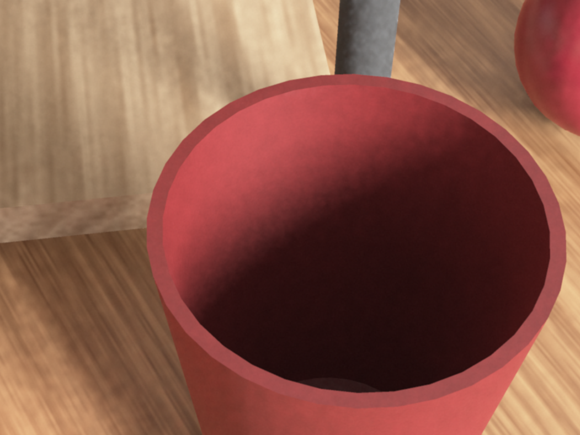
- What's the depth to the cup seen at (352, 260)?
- Approx. 30.5 cm
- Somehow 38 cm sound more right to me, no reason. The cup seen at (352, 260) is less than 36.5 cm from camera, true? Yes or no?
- Yes
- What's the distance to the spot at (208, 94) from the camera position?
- Approx. 38.1 cm
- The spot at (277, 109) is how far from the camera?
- Approx. 26.9 cm
